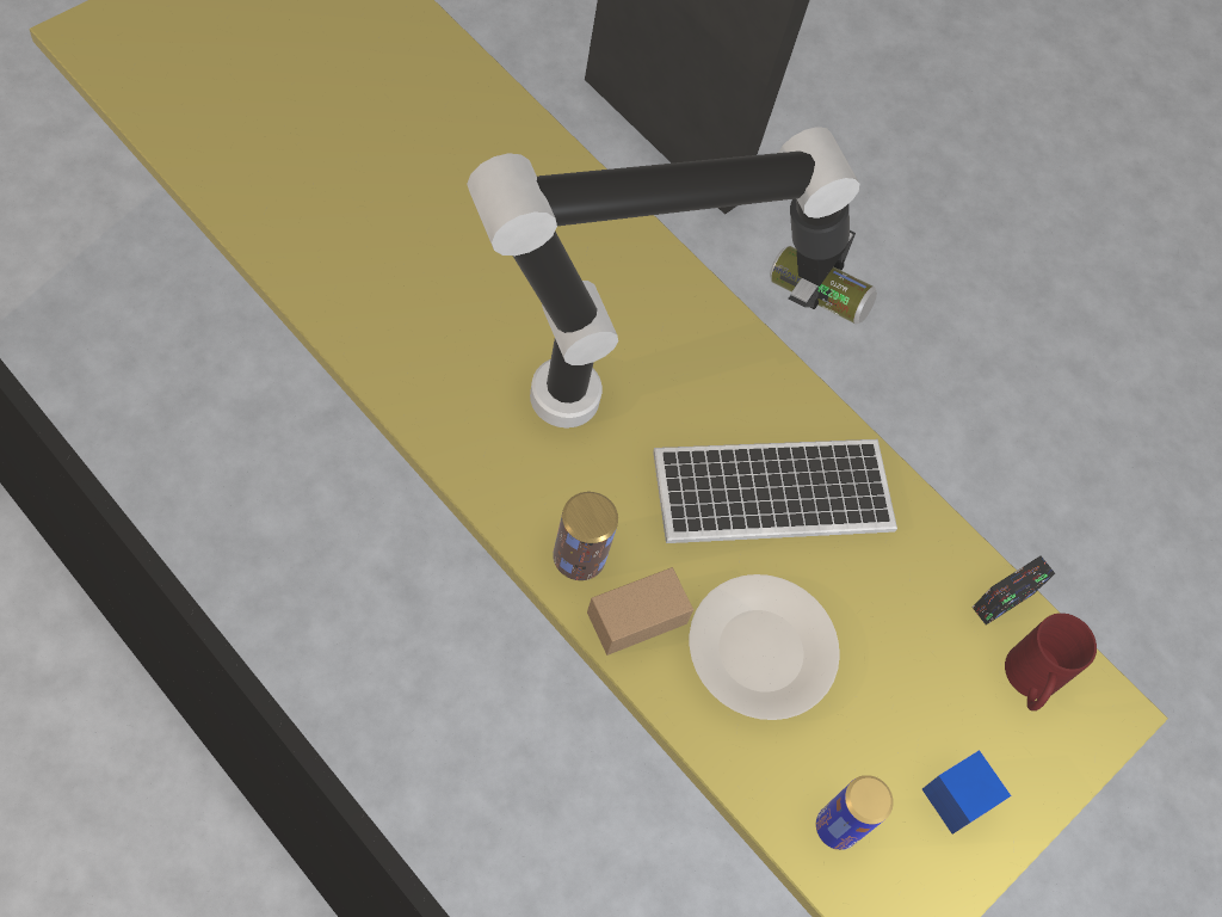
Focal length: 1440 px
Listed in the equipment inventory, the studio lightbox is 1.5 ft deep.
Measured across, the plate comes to 0.6 ft.
